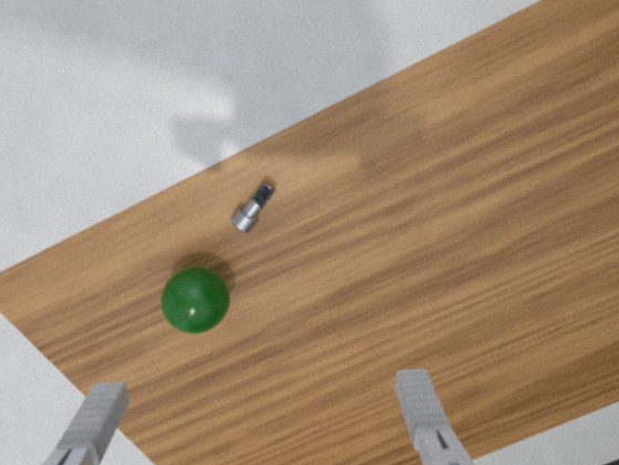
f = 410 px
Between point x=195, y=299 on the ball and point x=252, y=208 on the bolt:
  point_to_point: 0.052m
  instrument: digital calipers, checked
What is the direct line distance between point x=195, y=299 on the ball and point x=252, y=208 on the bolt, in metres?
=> 0.052m
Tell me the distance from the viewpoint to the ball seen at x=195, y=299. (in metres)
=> 0.199m
